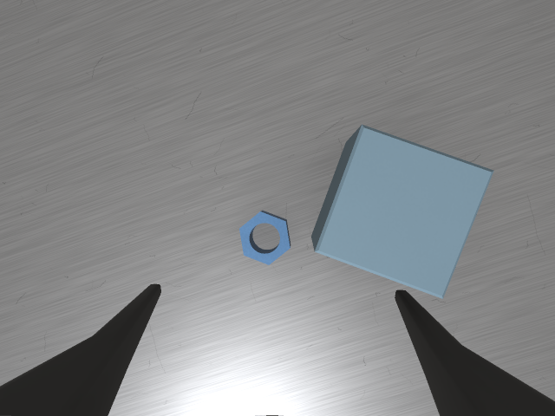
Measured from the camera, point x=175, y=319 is 162 mm away.
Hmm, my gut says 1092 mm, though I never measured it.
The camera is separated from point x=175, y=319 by 162 mm.
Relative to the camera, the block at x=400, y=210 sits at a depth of 112 mm.
